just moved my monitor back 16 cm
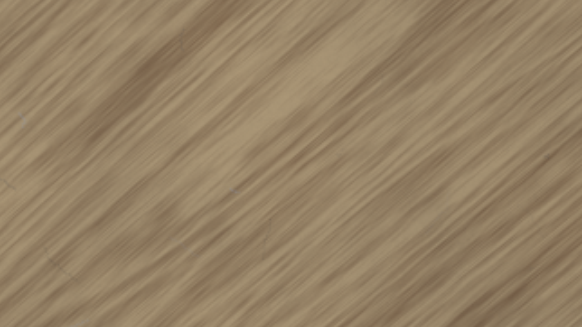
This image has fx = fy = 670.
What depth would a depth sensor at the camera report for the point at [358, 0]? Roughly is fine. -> 17 cm
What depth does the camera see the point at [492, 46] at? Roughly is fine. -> 17 cm
